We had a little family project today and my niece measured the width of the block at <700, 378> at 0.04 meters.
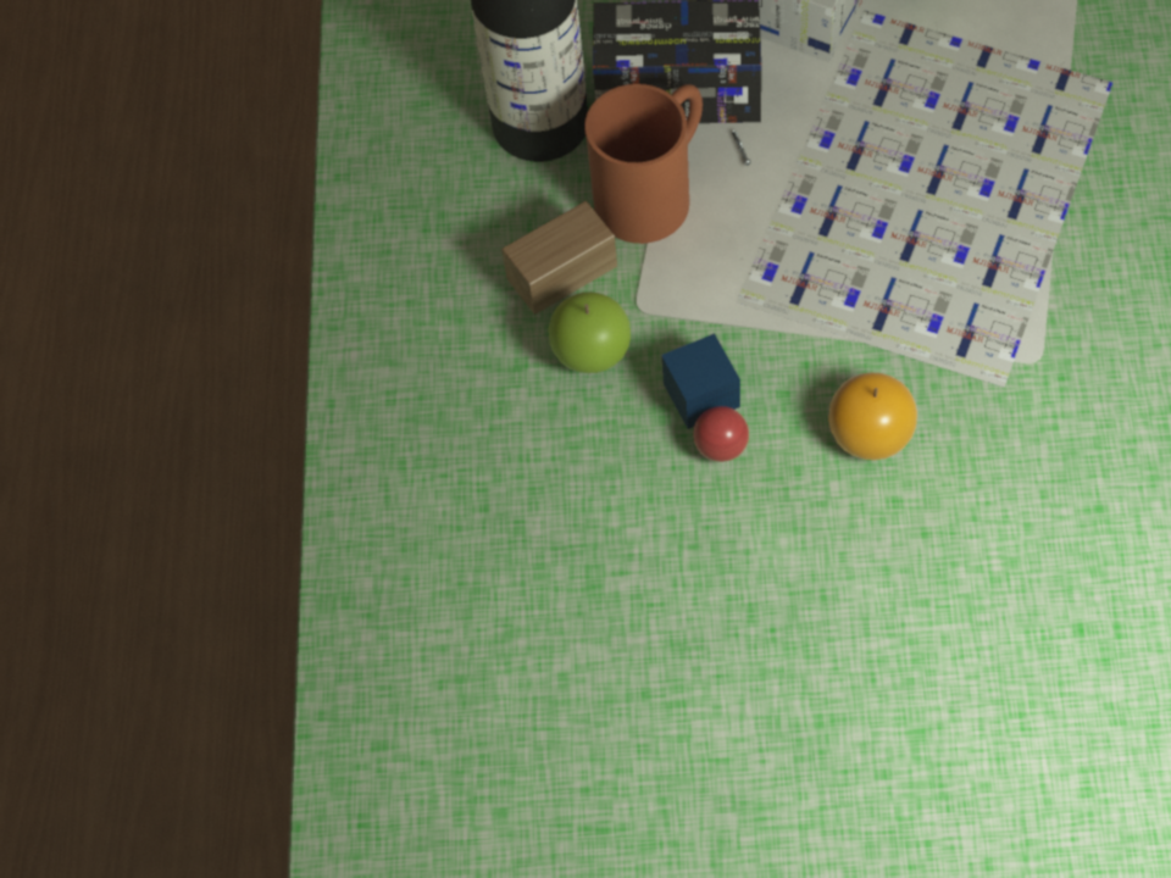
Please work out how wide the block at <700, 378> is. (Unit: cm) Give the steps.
Physical size = 4.0 cm (your figure)
No estimate is needed, so the answer is 4.0 cm.
